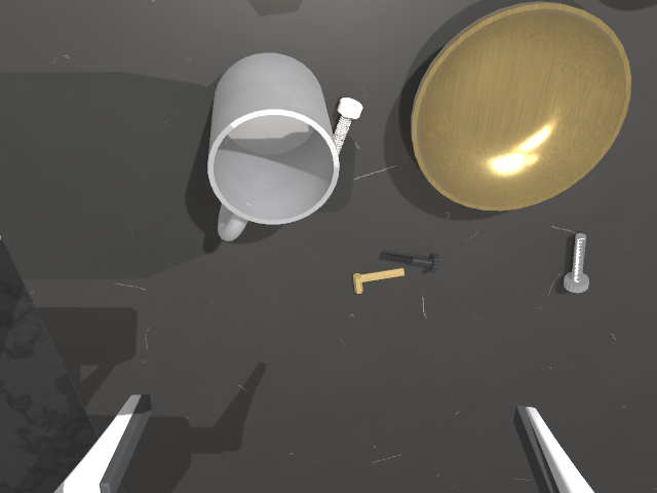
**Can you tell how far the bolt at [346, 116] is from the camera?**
400 mm.

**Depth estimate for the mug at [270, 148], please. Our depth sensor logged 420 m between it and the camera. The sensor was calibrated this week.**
It looks closer to 420 mm, so I'd double-check that 420 m.

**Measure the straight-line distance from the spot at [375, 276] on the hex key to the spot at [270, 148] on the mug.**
That's roughly 137 mm.

